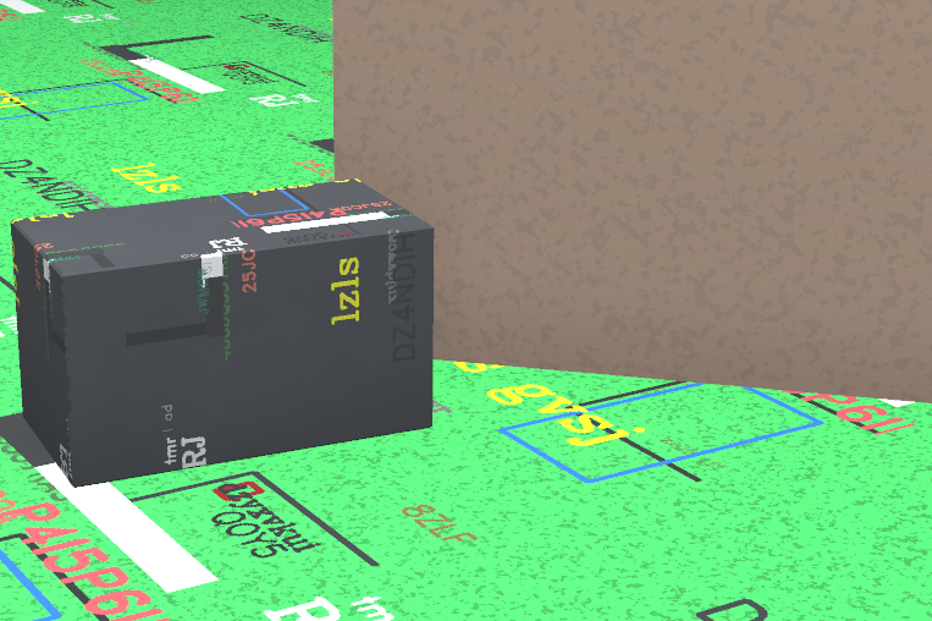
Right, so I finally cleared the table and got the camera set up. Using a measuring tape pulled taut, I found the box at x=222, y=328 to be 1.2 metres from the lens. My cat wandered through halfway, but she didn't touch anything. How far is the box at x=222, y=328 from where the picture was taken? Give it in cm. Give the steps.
Depth ≈ 120.0 cm, as given
There's nothing to calculate: the depth is 120.0 cm.
